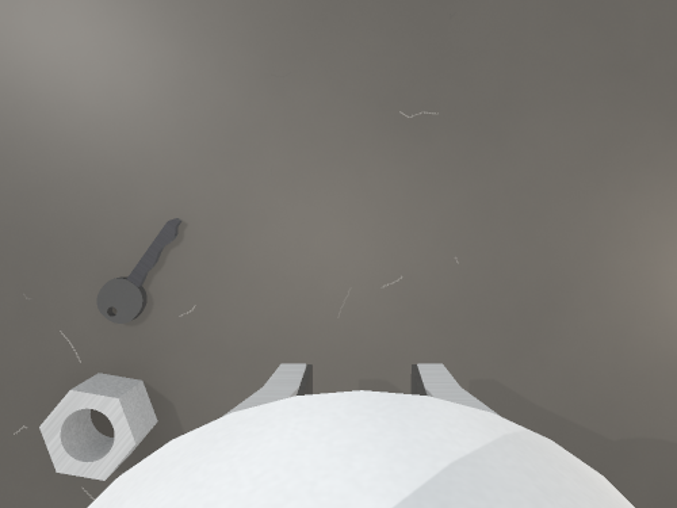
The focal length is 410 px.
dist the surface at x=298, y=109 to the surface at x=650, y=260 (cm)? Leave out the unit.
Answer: 16
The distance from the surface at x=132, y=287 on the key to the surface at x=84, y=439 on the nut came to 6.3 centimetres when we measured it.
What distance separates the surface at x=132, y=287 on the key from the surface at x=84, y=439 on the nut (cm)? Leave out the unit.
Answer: 6.3
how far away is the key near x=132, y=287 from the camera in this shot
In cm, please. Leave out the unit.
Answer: 17.4
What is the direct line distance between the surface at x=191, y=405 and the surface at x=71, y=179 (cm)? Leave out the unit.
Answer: 10.7
